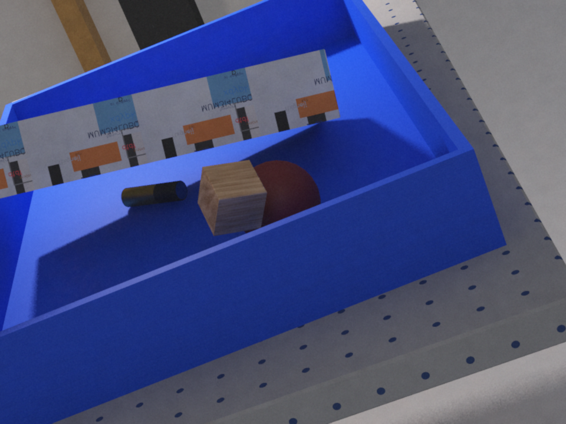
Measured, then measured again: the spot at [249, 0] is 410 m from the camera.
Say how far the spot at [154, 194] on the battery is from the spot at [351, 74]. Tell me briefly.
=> Close to 26.1 cm.
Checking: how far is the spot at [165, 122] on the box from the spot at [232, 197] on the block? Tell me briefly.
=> Straight line: 12.5 cm.
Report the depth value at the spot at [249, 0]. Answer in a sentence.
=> 410 m can't be right. It looks like about 413.2 cm.
